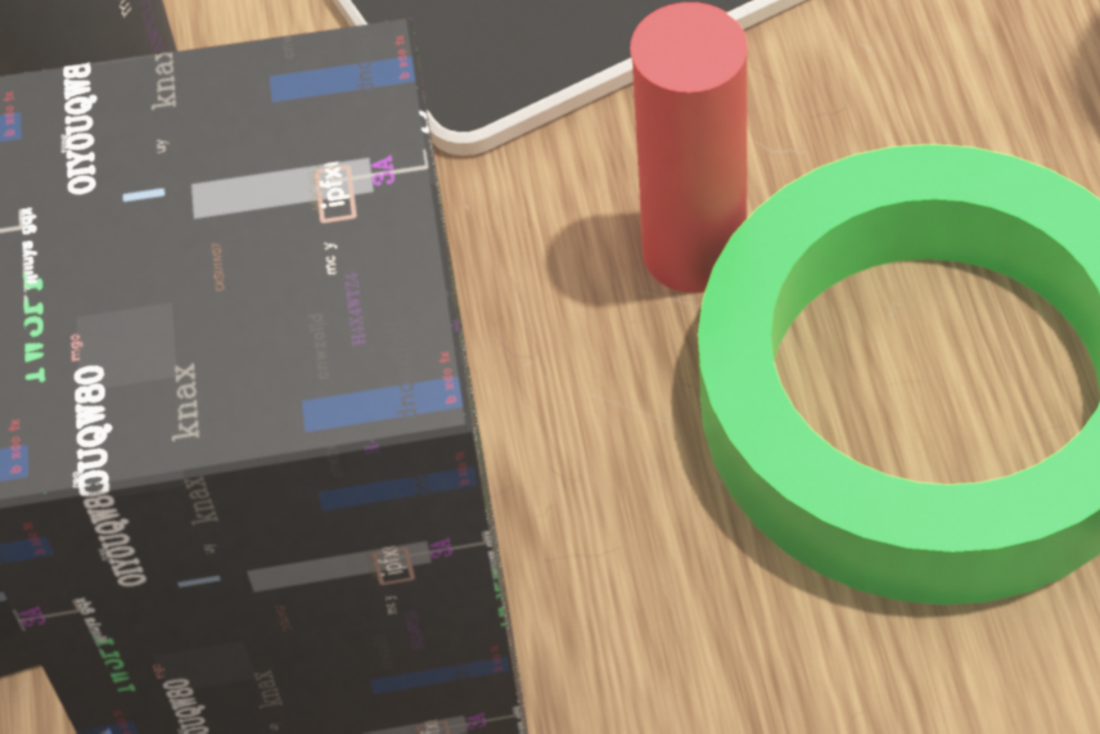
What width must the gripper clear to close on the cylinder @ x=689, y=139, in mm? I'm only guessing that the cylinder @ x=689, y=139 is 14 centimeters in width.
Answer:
Approximately 24 millimetres
